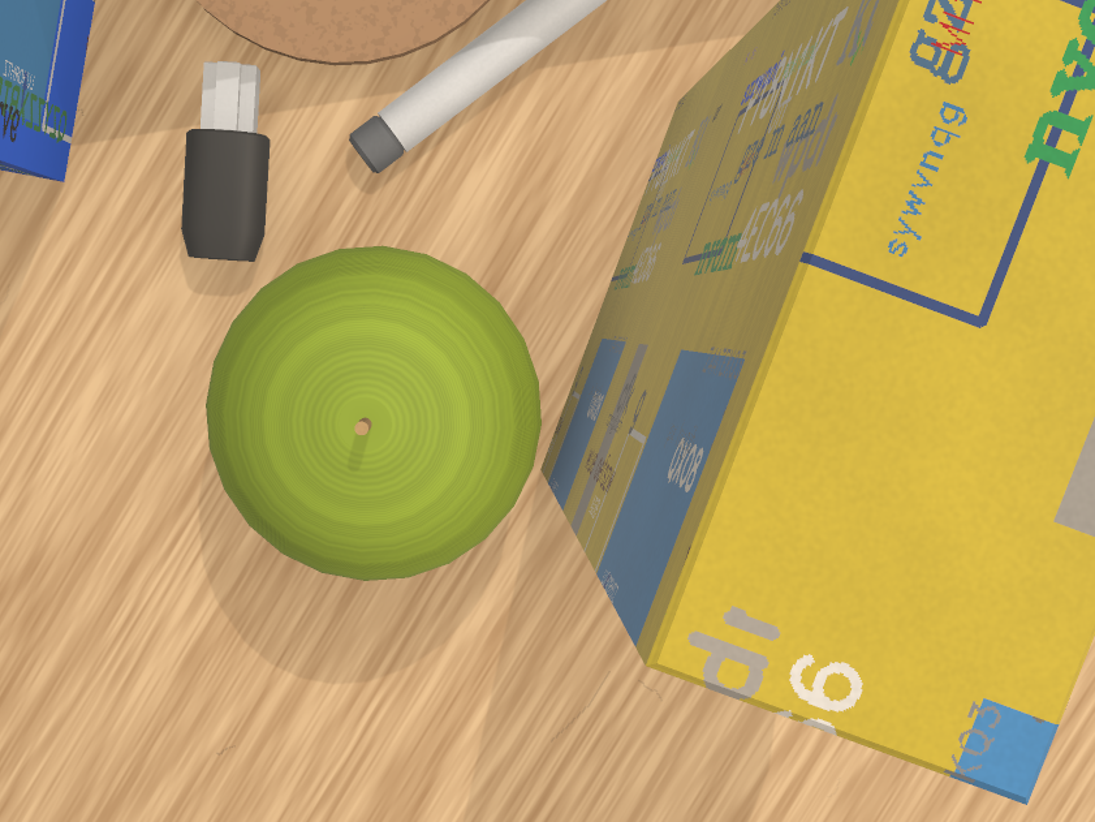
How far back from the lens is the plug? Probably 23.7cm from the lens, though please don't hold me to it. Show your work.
True span ≈ 4.3 cm
Edge pixels: (221, 258), (232, 63)
Span in pixels = sqrt((232 - 221)^2 + (258 - 63)^2) = 195 px
Focal length ≈ 1450 px
Distance = focal length * true span / span in pixels = 1450 * 4.3 / 195 = 32.0 cm
